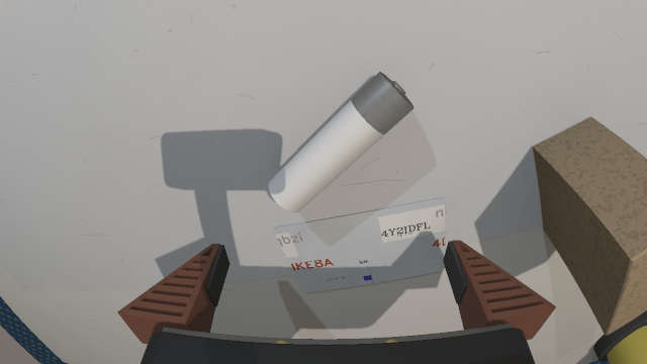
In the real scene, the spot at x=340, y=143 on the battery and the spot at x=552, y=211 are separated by 114 millimetres, point to point.
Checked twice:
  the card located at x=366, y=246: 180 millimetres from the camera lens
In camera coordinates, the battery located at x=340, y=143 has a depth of 126 millimetres.
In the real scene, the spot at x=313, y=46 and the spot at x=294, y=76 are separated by 15 millimetres, point to point.
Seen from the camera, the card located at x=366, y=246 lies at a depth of 180 millimetres.
